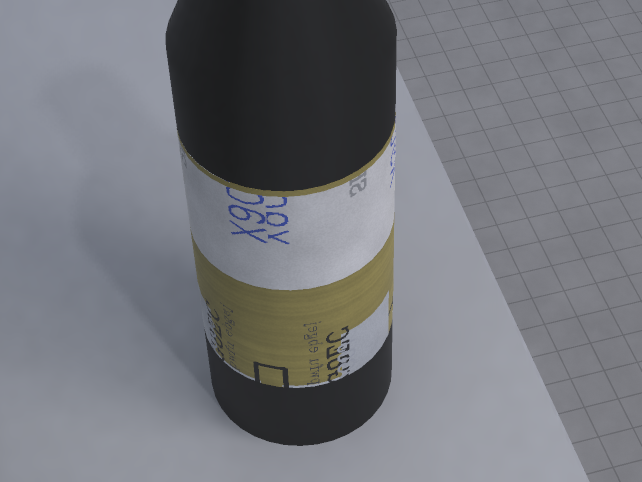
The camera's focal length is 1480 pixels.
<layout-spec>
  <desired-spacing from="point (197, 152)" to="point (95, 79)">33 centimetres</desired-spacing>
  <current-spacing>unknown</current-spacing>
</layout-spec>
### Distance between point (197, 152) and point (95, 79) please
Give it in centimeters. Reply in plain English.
Estimated: 27.1 cm.

